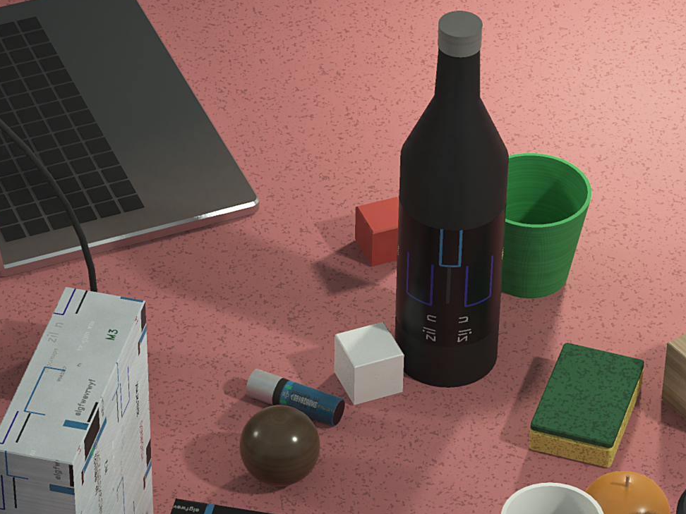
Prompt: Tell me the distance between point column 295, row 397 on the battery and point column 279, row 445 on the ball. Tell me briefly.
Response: roughly 0.09 m

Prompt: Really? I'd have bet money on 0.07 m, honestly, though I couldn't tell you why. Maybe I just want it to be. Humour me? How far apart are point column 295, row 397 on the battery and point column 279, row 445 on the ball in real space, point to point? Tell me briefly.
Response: 0.09 m or so.

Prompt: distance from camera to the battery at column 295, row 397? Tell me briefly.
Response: 2.3 m.

